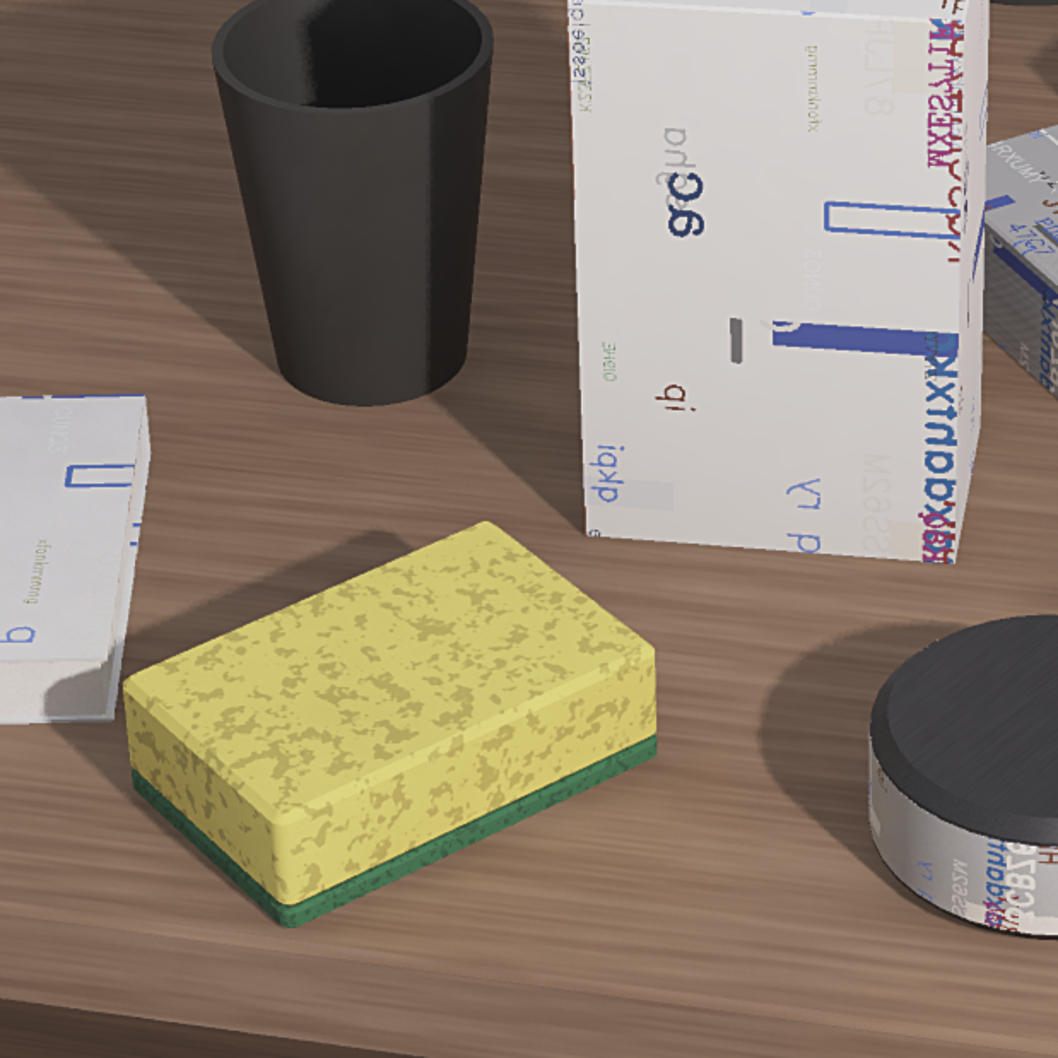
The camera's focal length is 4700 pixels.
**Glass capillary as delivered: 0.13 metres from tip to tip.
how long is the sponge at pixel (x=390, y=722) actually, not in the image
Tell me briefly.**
Roughly 0.115 metres at its longest.

